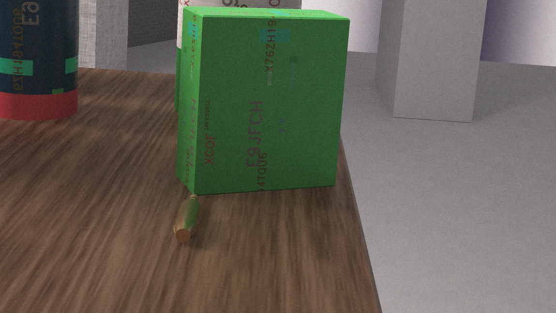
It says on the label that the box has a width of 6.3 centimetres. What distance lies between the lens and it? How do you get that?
True size ≈ 6.3 cm, as given
Endpoints: (179, 99), (342, 106)
Size in the image = √((342 - 179)² + (106 - 99)²) = 163 px
Focal length ≈ 860 px
Depth = focal length × true size / size in the image = 860 × 6.3 / 163 = 33.2 cm
